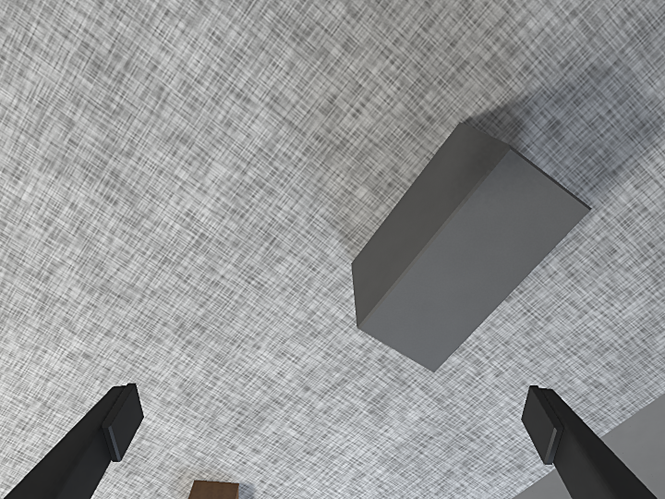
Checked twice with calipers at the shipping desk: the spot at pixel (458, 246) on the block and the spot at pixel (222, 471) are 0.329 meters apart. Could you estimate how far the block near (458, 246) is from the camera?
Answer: 0.216 meters
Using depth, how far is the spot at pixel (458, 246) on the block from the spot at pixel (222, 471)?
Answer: 0.329 meters
